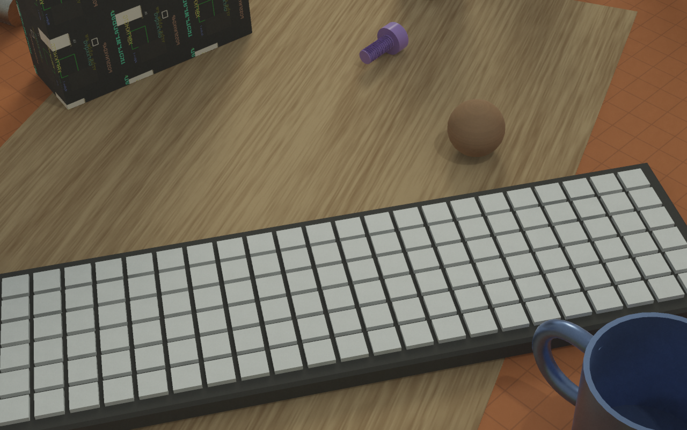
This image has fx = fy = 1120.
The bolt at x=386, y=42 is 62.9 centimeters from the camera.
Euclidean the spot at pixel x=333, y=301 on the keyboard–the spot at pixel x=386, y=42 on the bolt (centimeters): 19.9
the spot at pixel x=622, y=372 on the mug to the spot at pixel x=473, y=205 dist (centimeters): 12.2
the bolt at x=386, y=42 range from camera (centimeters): 62.9
